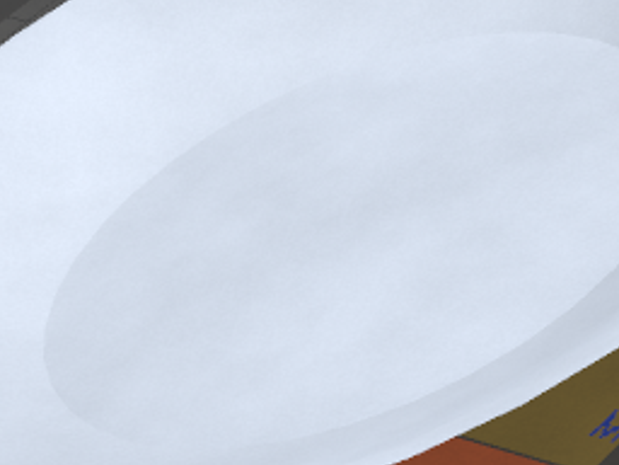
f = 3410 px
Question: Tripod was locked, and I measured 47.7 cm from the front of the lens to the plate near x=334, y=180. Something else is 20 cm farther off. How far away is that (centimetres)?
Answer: 67.7 cm.

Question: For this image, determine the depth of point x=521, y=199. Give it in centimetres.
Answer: ~45.3 cm.

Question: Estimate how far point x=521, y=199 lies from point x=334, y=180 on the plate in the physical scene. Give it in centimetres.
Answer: ~3.4 cm.

